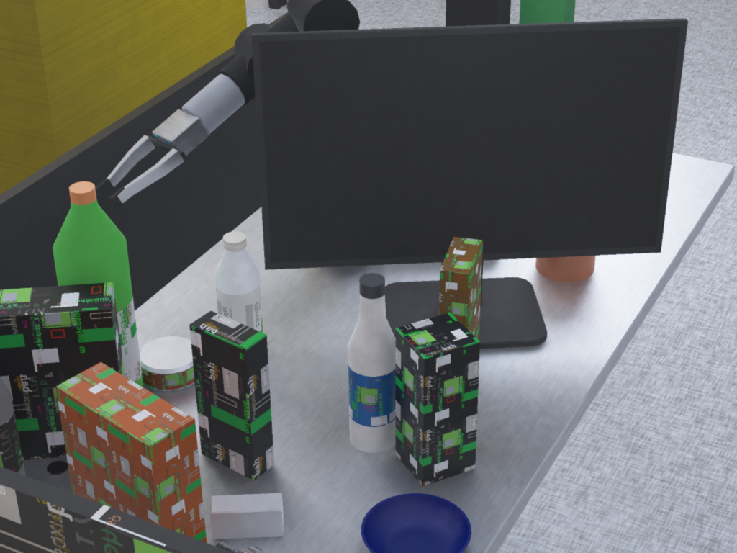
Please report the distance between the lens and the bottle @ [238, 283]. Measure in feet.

5.9 ft

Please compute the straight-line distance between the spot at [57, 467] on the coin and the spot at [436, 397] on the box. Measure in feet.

1.6 ft

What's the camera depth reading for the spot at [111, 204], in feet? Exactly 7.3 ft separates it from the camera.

7.3 ft

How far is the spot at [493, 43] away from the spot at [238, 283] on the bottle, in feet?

1.5 ft

